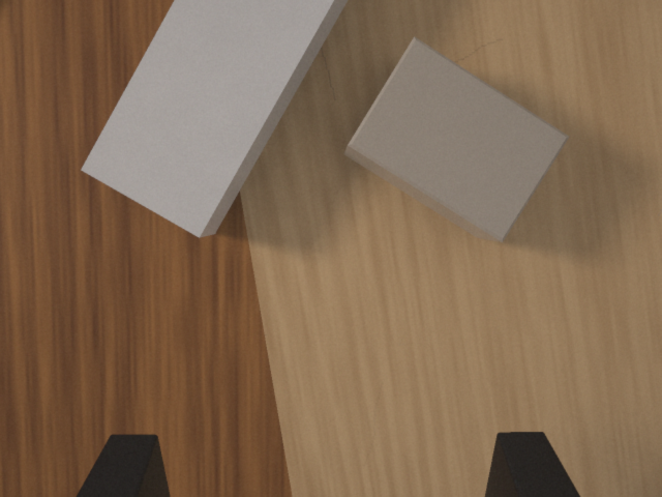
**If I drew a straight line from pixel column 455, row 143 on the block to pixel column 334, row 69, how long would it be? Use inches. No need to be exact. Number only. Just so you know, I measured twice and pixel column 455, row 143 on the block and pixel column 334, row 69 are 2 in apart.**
2

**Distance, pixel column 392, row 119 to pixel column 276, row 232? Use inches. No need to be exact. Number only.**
2

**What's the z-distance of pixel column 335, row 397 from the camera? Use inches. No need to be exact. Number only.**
8

